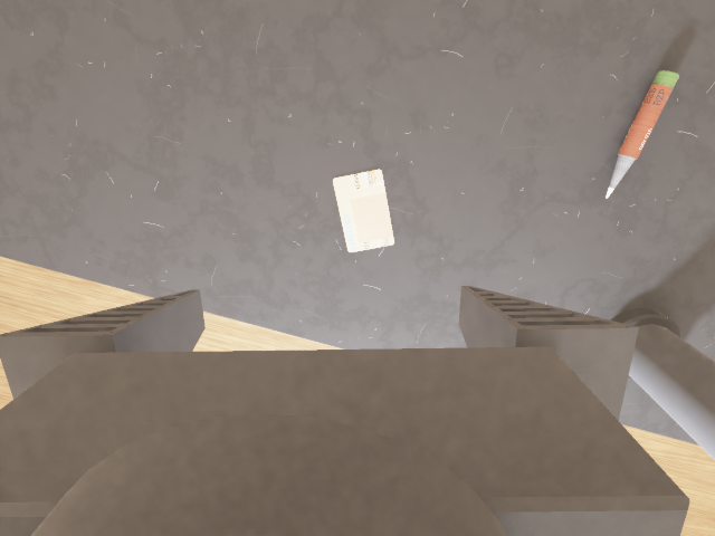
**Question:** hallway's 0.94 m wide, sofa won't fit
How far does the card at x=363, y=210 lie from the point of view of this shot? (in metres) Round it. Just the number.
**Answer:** 0.45

